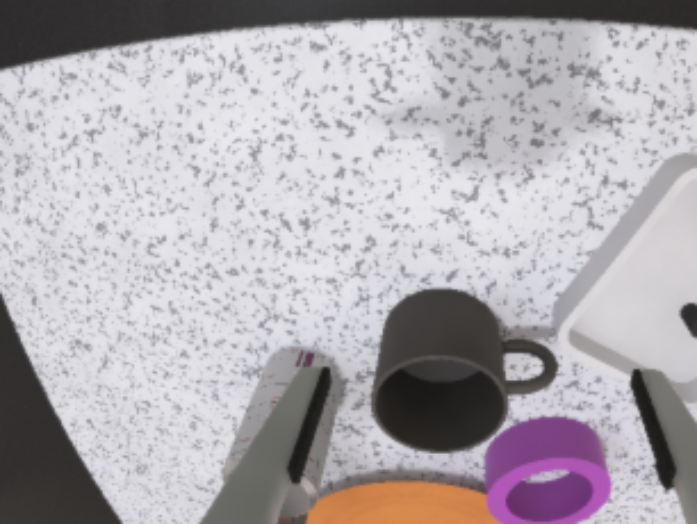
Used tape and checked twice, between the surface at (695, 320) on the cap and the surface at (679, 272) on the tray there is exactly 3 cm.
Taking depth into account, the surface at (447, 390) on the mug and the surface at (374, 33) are 21.1 cm apart.
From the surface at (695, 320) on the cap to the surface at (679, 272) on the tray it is 3 cm.
